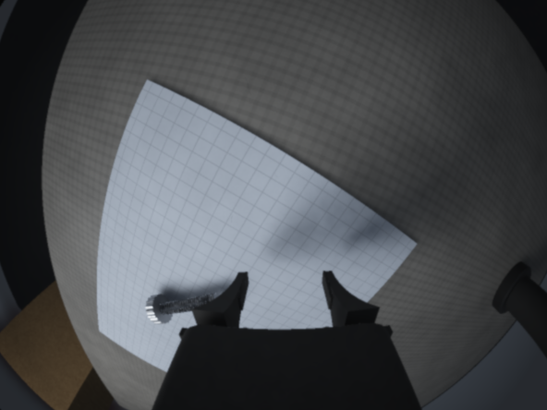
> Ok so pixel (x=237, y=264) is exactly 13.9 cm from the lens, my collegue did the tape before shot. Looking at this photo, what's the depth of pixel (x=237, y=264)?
I'll go with the given 13.9 cm.
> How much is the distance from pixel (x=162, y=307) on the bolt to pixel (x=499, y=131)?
Straight line: 31.3 cm.
